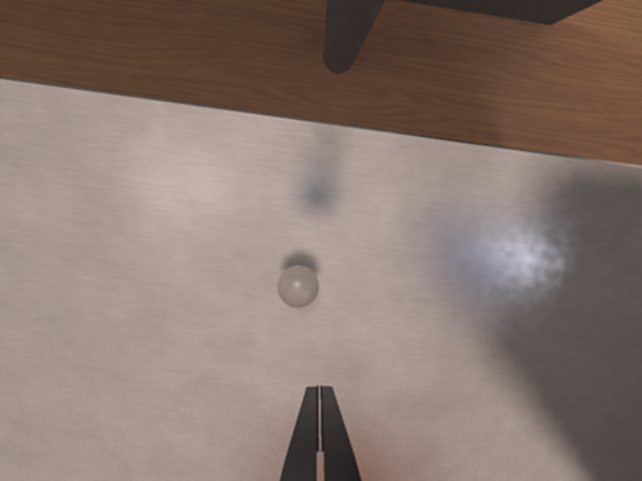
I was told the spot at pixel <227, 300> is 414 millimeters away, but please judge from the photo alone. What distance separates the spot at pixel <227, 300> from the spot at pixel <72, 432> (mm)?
305 mm
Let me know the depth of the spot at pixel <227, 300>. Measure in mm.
323 mm
